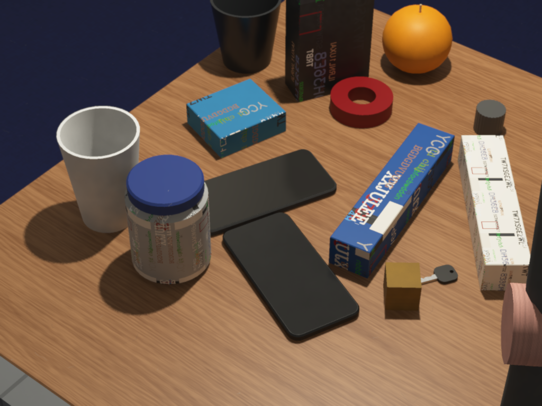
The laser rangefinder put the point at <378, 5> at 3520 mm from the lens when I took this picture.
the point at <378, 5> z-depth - 3520 mm.
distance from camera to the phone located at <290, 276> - 1301 mm.
